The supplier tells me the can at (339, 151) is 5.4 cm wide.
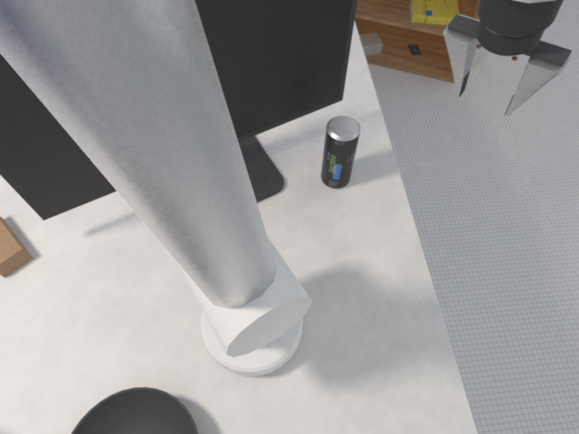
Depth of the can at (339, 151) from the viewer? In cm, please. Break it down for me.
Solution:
Physical size ≈ 5.4 cm (given)
Endpoints: (323, 149), (355, 155)
Size in the image = √((355 − 323)² + (155 − 149)²) = 33 px
Focal length ≈ 420 px
Depth = focal length × physical size ÷ size in the image = 420 × 5.4 ÷ 33 = 68.7 cm
